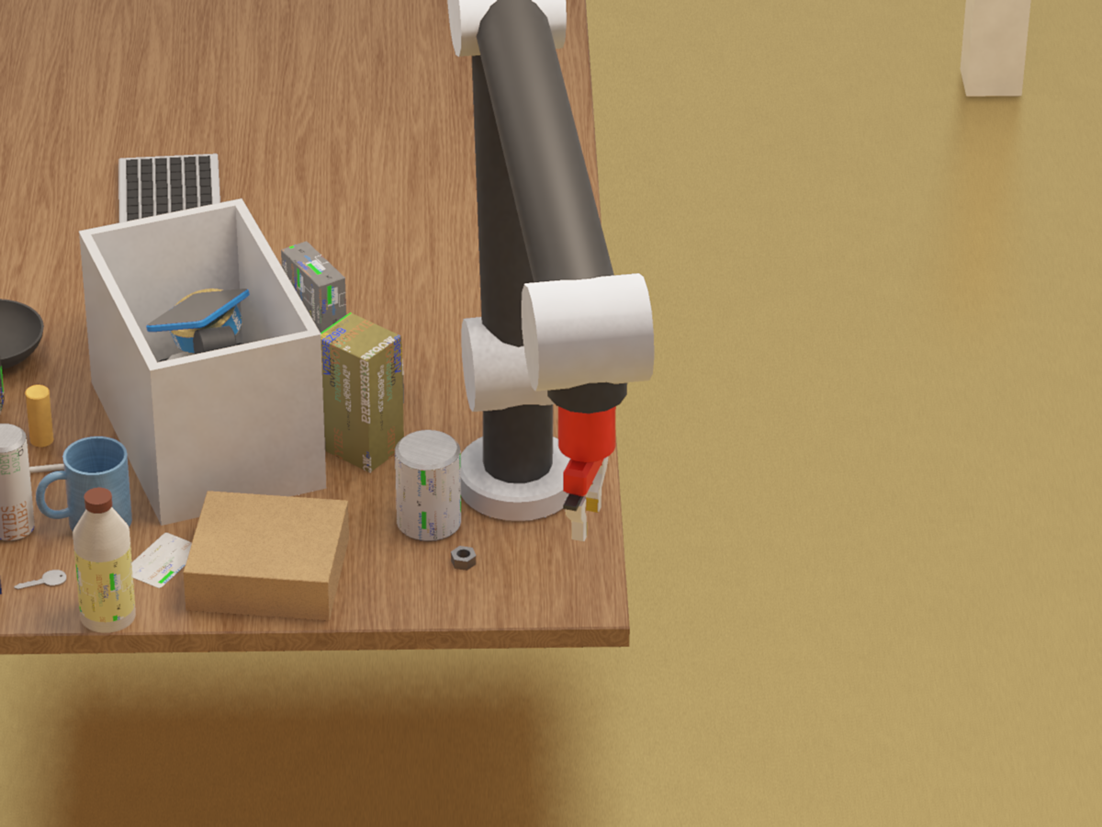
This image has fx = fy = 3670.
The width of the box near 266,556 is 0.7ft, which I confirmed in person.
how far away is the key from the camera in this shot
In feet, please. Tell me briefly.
The distance between the lens and the key is 16.9ft.
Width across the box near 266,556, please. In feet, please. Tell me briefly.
For the box near 266,556, the width is 0.7ft.
